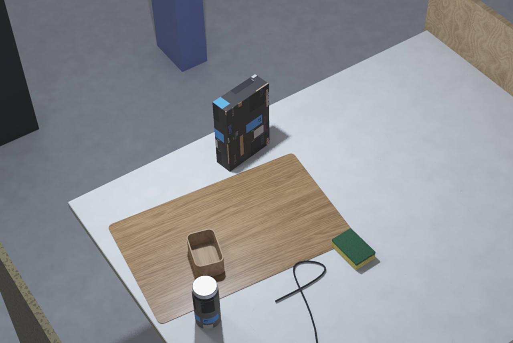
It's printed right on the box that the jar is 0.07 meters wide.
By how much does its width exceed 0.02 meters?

0.05 meters

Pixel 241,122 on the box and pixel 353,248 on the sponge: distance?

0.52 meters

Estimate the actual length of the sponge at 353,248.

0.12 meters

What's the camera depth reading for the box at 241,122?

2.77 meters

